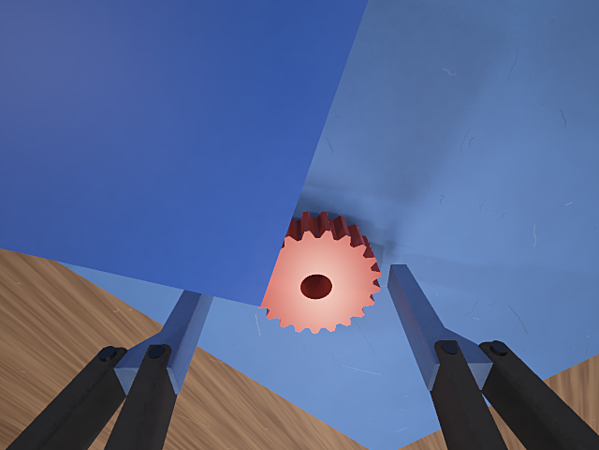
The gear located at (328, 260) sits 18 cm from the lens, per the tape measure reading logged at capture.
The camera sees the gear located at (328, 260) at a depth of 18 cm.
